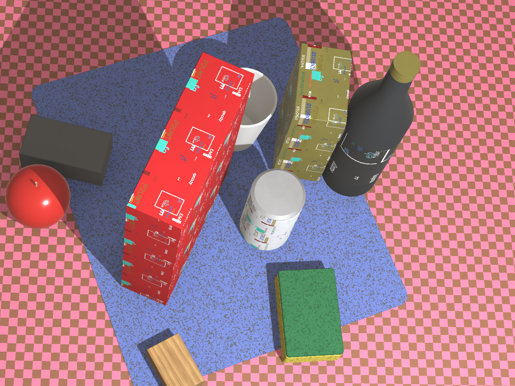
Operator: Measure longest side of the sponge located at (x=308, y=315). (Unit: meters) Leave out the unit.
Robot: 0.11
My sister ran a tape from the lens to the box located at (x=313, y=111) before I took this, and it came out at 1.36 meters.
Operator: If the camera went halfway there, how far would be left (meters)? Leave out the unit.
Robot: 0.68
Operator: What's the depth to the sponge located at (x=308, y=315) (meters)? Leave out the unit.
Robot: 1.42
